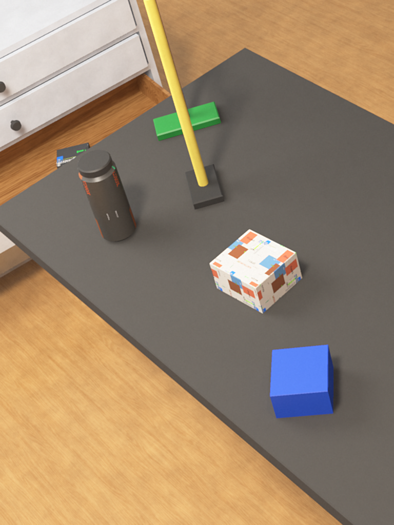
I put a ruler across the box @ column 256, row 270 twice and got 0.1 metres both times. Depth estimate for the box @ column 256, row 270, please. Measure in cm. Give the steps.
Actual size: about 10.0 cm (from the question)
Edge pixels: (229, 294), (282, 246)
Size in pixels = sqrt((282 - 229)^2 + (294 - 246)^2) = 72 px
Focal length: about 1250 px
Depth = focal length * actual size / size in pixels = 1250 * 10.0 / 72 = 173.6 cm
